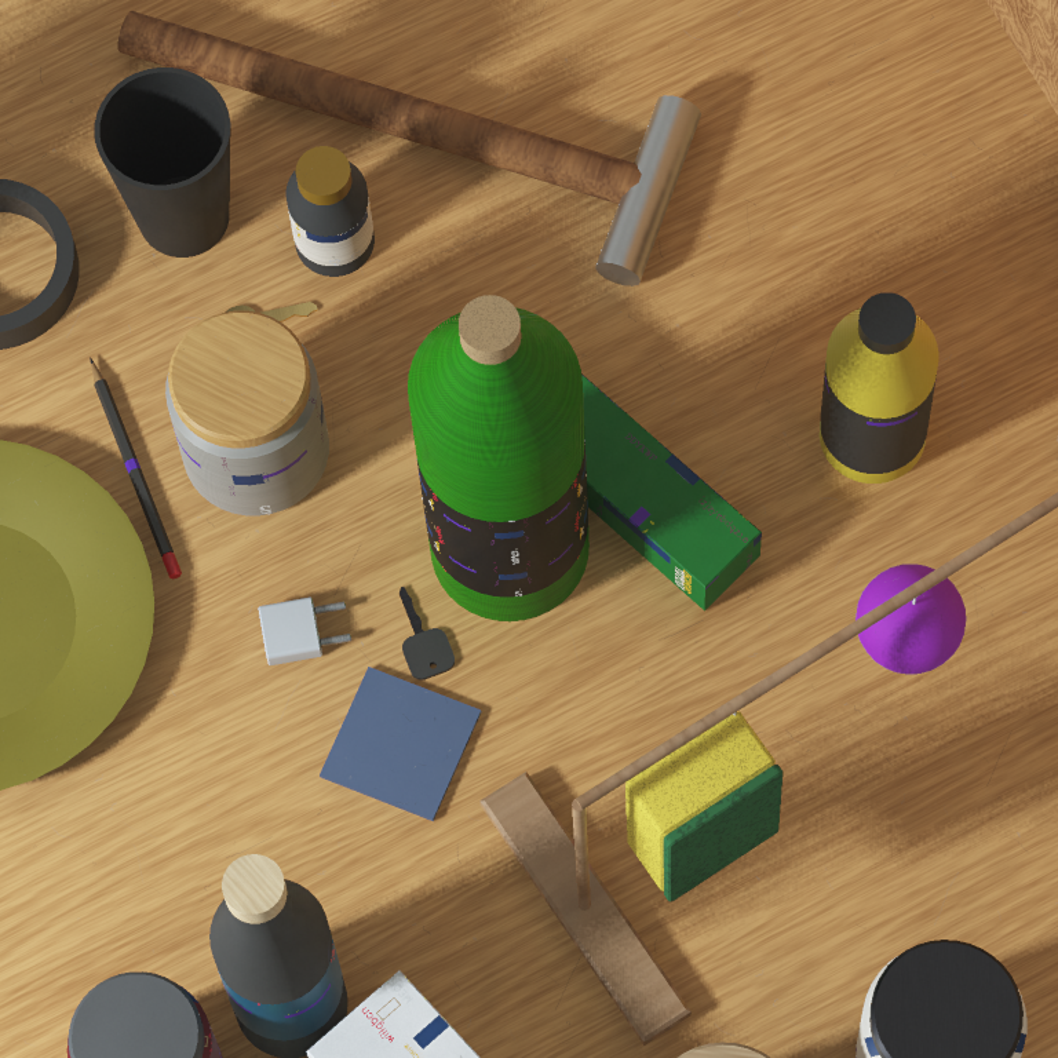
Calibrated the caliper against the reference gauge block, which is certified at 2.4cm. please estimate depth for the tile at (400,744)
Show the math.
True size ≈ 6.7 cm
Opposite edges: (344, 721), (456, 766)
Size in pixels = sqrt((456 - 344)^2 + (766 - 721)^2) = 121 px
Focal length ≈ 4250 px
Depth = focal length * true size / size in pixels = 4250 * 6.7 / 121 = 235.3 cm
